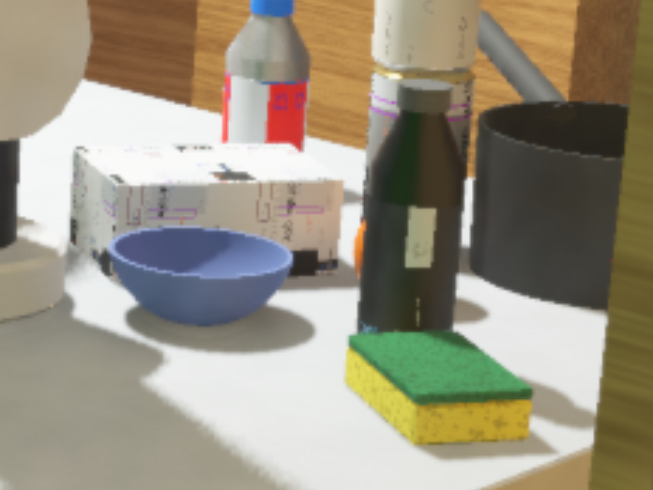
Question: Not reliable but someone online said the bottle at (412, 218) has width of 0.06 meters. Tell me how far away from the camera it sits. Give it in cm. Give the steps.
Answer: Physical size ≈ 5.4 cm
Edge pixels: (366, 204), (464, 213)
Size in pixels = √((464 - 366)² + (213 - 204)²) = 98 px
Focal length ≈ 2510 px
Depth = focal length × physical size / size in pixels = 2510 × 5.4 / 98 = 138.3 cm
